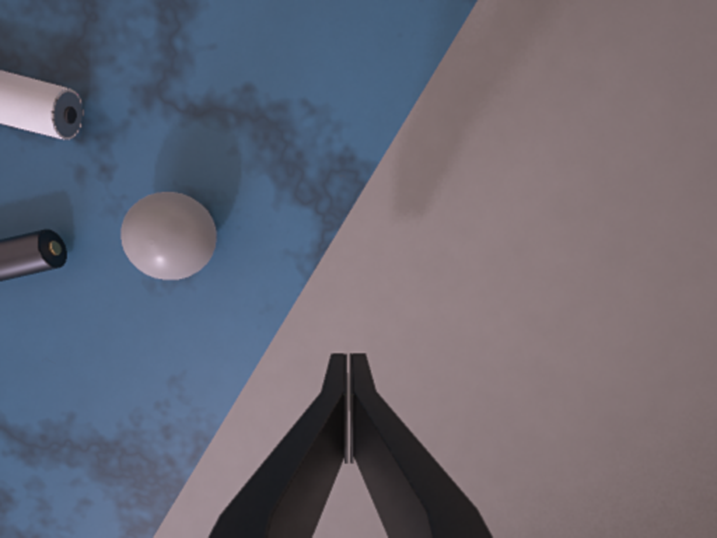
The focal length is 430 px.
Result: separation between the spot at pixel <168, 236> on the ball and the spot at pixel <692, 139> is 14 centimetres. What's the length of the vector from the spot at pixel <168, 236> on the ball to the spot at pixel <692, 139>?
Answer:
14 centimetres
